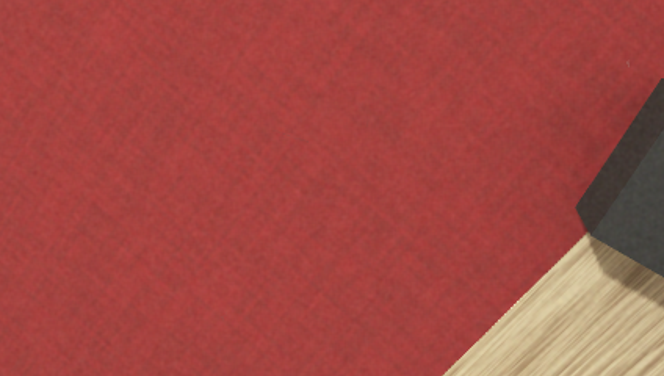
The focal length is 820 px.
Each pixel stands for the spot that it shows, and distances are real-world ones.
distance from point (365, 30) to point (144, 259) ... 125 mm.
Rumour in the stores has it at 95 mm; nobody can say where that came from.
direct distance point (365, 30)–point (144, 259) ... 125 mm.
